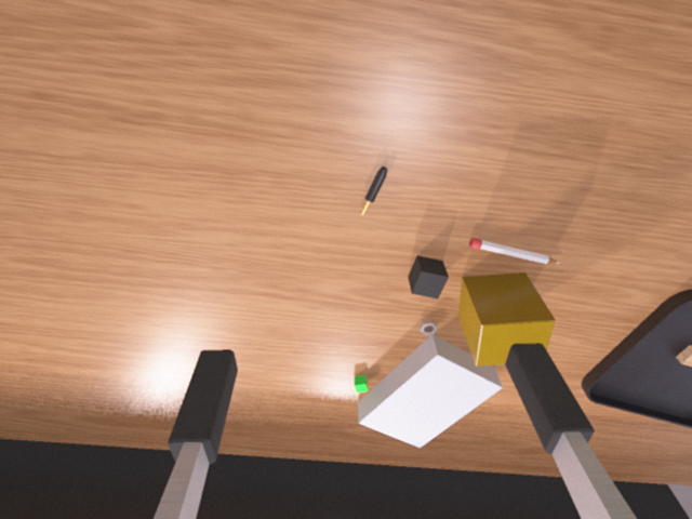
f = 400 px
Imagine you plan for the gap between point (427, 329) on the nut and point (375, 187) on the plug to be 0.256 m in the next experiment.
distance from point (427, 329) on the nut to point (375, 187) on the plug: 0.212 m
